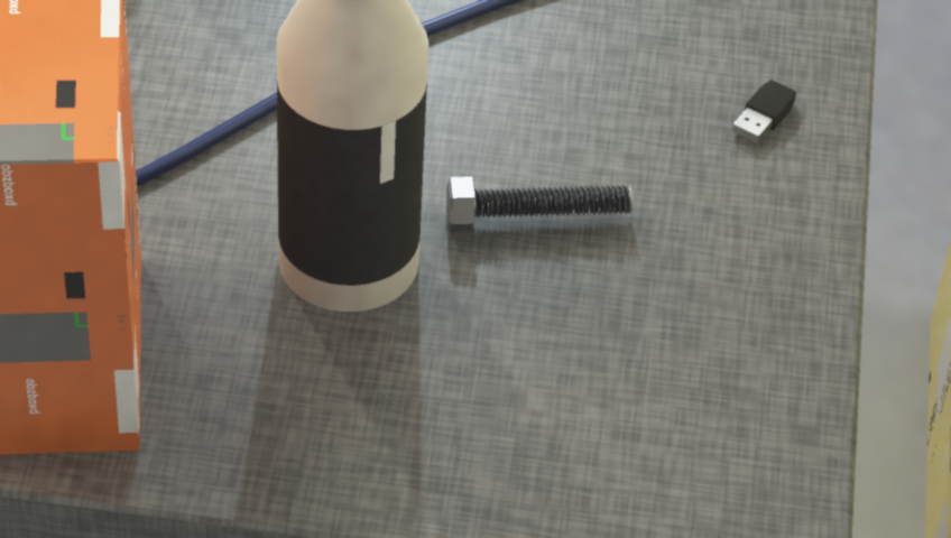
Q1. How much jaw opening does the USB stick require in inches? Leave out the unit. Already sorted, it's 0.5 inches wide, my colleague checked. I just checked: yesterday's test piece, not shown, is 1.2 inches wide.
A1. 0.5

